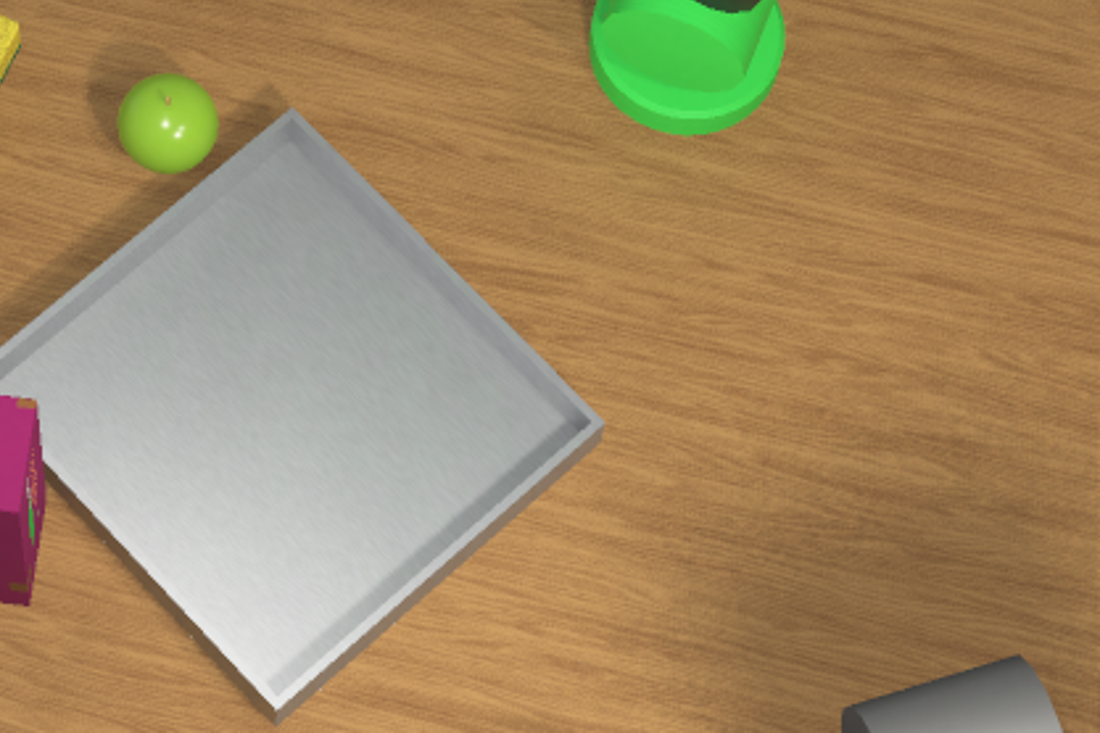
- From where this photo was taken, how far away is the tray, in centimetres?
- Looks like 285 cm.
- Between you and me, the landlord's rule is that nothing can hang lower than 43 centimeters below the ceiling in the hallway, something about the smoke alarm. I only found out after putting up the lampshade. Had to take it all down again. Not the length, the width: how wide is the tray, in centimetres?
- Maybe 29 cm.
